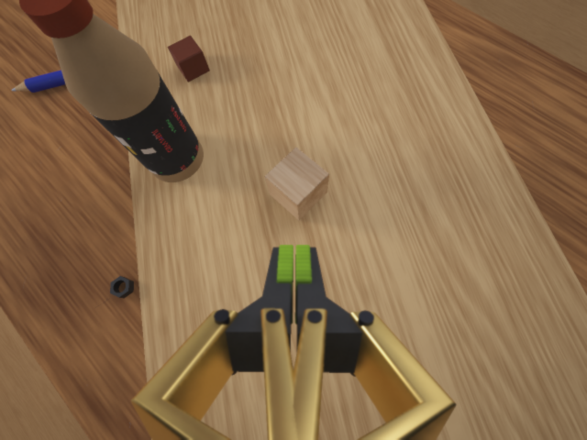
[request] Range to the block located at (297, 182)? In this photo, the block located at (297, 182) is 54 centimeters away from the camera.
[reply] 54 centimeters
